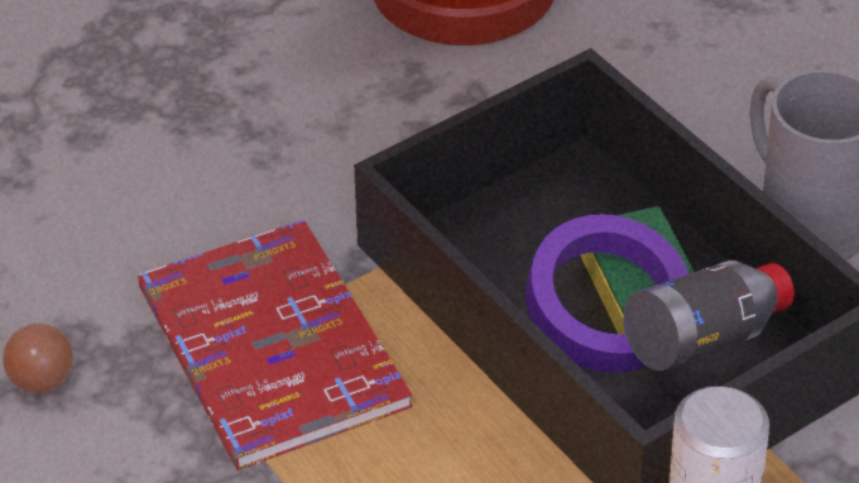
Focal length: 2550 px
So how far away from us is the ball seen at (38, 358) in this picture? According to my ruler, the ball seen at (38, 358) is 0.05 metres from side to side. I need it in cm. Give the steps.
True span ≈ 5.0 cm, as given
Edge pixels: (3, 357), (72, 357)
Span in pixels = 72 - 3 = 69 px
Depth = focal length * true span / span in pixels = 2550 * 5.0 / 69 = 184.8 cm
